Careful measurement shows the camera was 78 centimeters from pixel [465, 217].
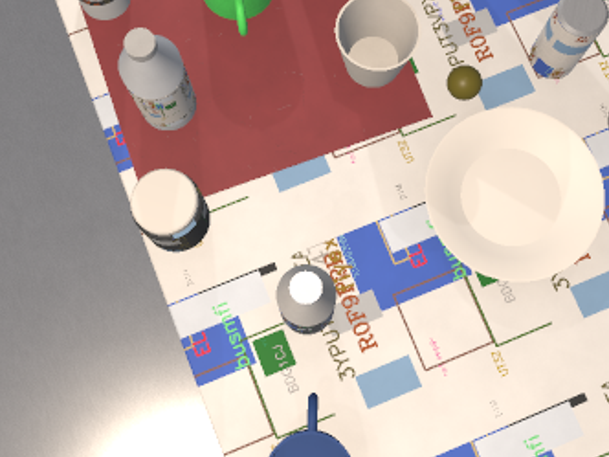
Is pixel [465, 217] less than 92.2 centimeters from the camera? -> Yes.
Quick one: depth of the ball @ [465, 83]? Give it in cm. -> Relative to the camera, the ball @ [465, 83] sits at a depth of 77.5 centimeters.
